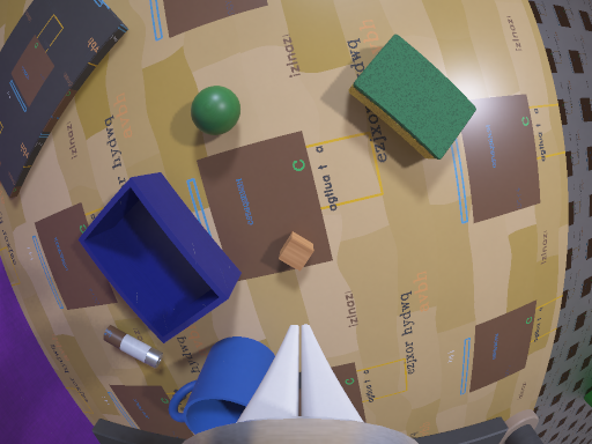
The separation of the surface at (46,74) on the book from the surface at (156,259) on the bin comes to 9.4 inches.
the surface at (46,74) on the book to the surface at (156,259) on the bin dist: 9.4 inches
